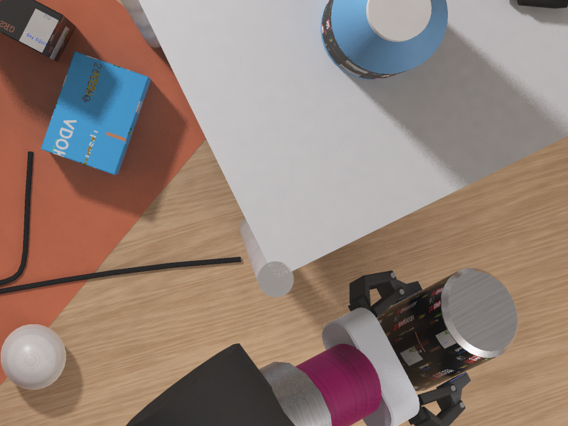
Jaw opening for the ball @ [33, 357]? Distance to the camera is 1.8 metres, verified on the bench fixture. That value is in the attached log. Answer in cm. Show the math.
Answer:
Depth = 180.0 cm (your figure)
Edge pixels: (10, 379), (56, 333)
Apparent size = √((56 − 10)² + (379 − 333)²) = 65 px
Focal length ≈ 2100 px
Actual size = depth × apparent size ÷ focal length = 180.0 × 65 ÷ 2100 = 5.6 cm
